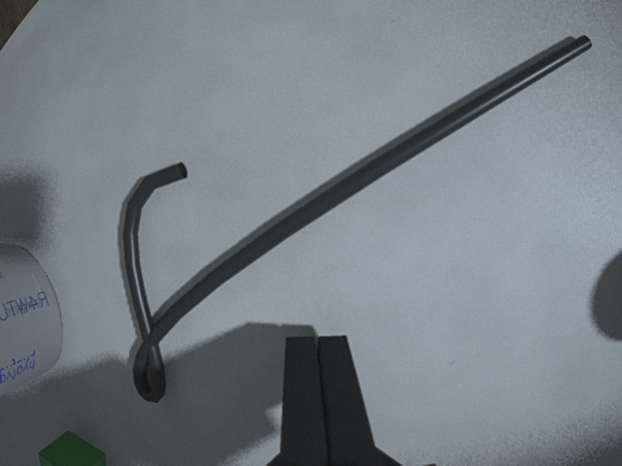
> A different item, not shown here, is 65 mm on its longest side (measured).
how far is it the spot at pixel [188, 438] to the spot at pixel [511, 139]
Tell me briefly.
Roughly 170 mm in a straight line.
